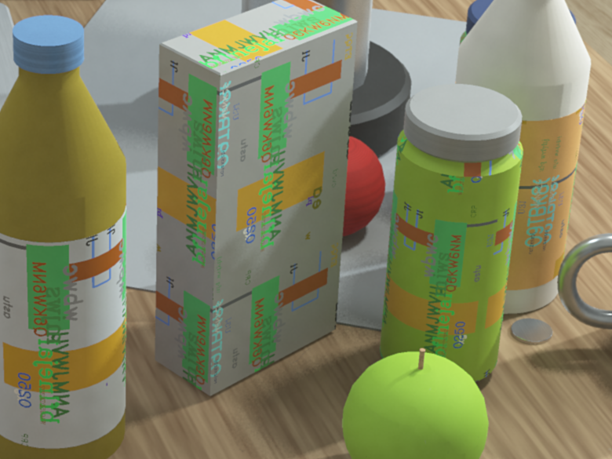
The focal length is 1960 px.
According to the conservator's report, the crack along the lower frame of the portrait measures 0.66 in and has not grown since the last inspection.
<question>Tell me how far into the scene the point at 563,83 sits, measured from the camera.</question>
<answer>38.6 in</answer>
